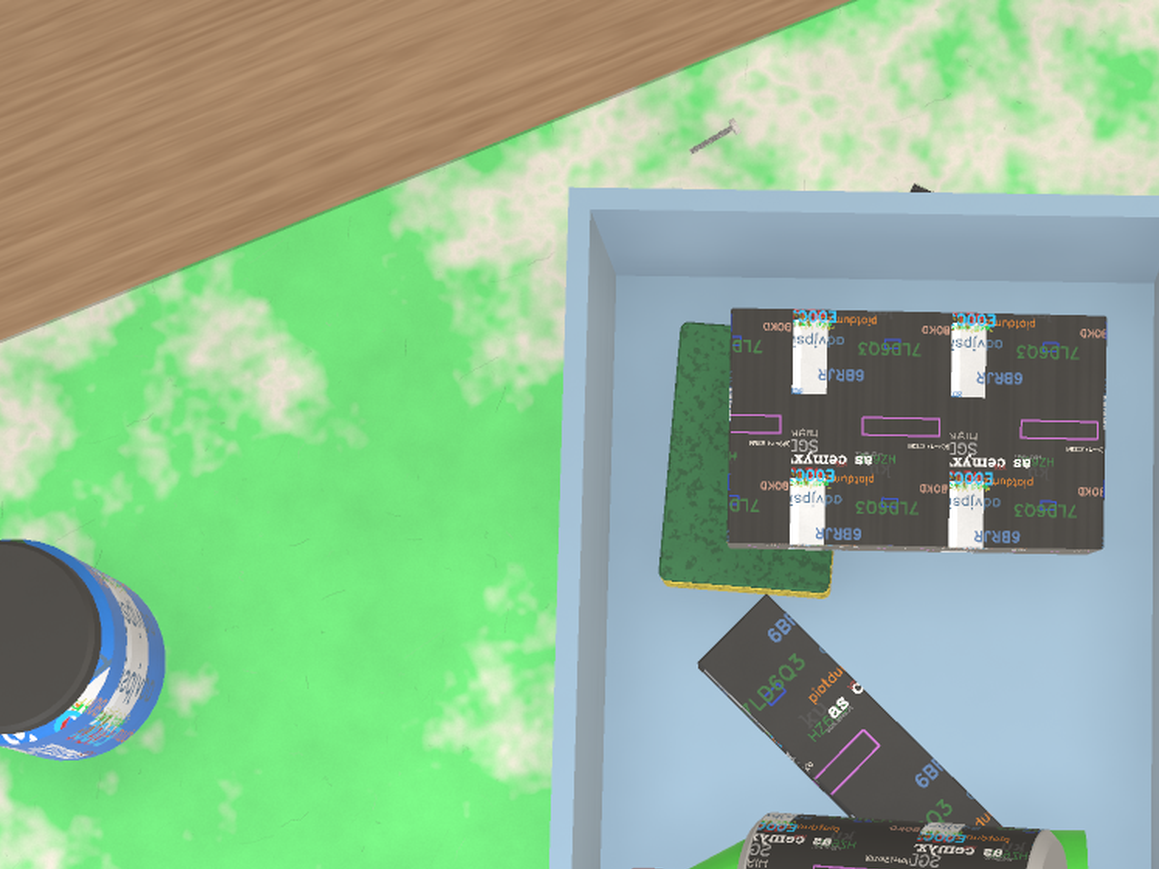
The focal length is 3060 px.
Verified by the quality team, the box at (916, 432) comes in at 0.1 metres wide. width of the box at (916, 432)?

0.1 metres

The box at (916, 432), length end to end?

0.16 metres

